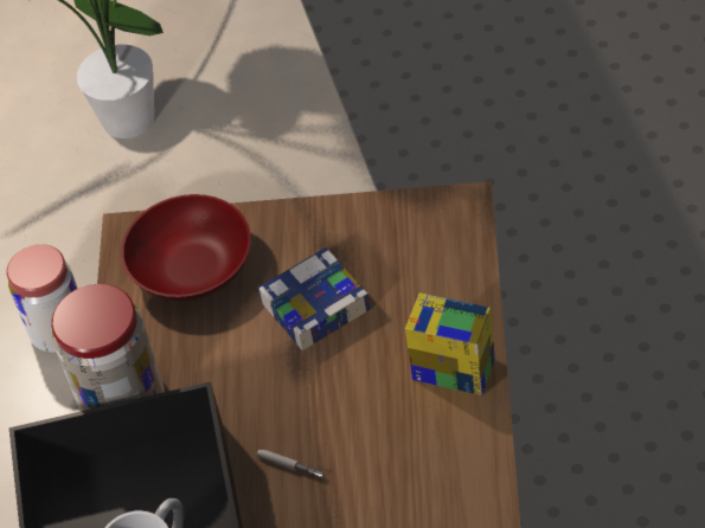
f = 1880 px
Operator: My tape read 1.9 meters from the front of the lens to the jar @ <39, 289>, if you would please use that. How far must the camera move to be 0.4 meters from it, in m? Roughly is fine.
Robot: 1.5 meters
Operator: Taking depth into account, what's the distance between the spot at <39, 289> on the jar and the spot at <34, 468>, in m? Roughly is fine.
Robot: 0.2 meters
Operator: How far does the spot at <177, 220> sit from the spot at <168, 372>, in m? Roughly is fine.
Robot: 0.2 meters
